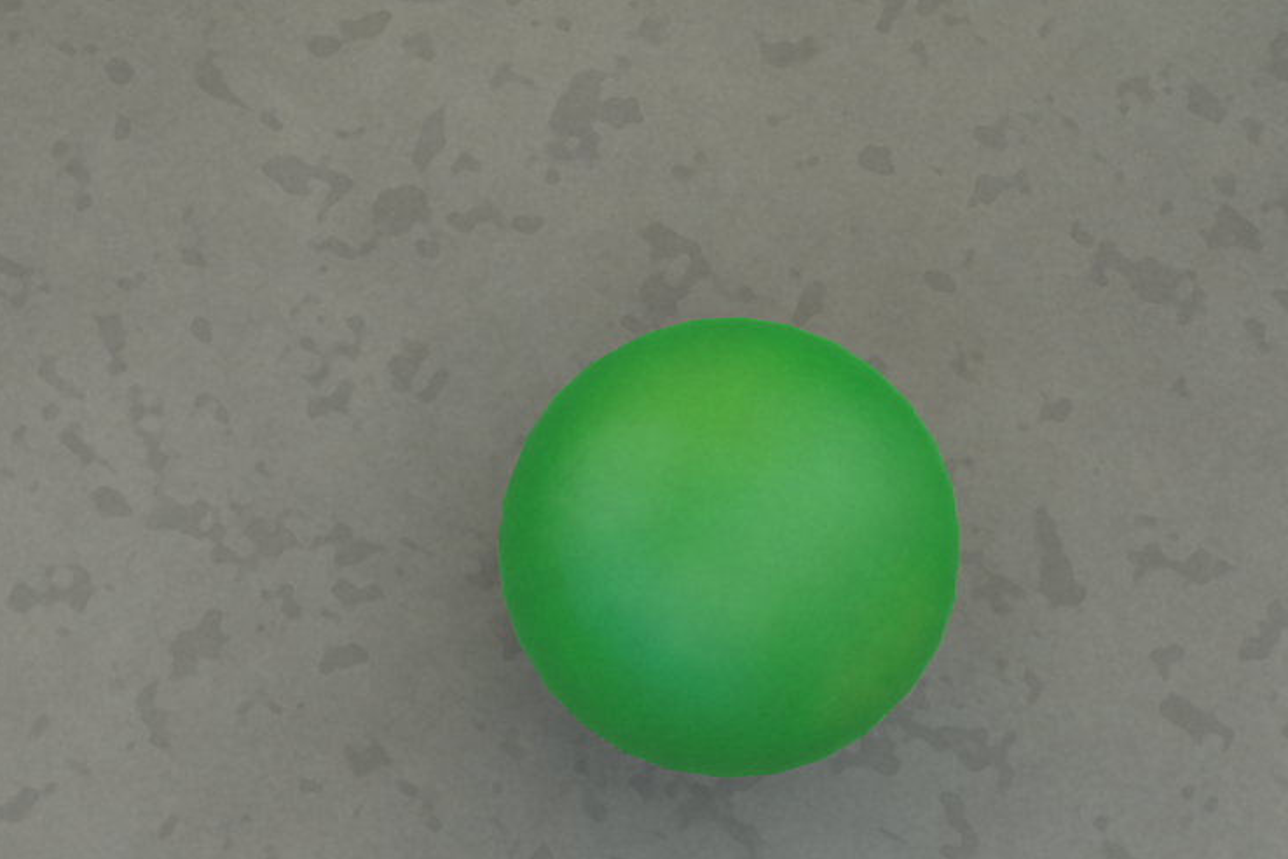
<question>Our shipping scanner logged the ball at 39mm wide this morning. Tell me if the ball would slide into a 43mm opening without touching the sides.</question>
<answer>Yep.</answer>
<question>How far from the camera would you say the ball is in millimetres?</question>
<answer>301mm.</answer>
